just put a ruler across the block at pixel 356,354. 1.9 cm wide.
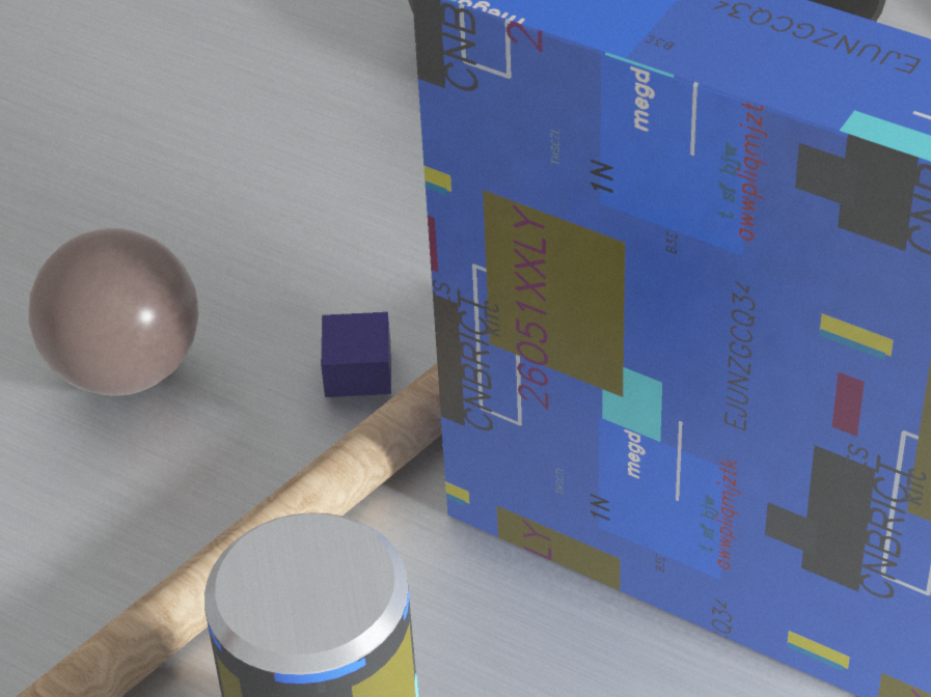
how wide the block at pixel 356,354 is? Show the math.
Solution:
Physical size = 1.9 cm, as given
So the width is 1.9 cm.
